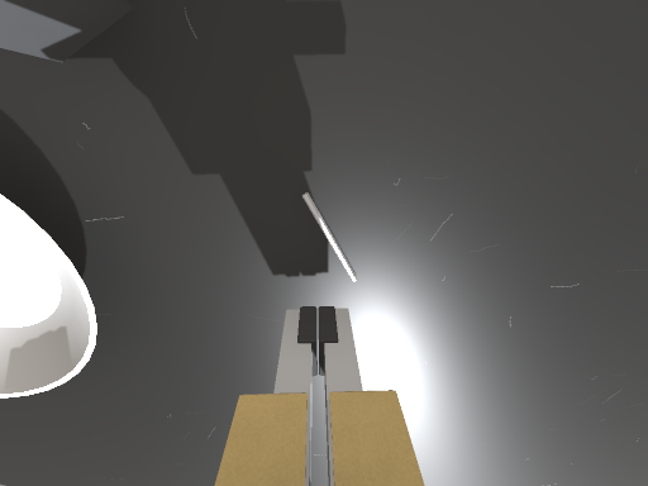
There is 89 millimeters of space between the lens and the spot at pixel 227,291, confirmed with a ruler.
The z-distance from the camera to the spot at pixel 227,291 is 89 millimeters.
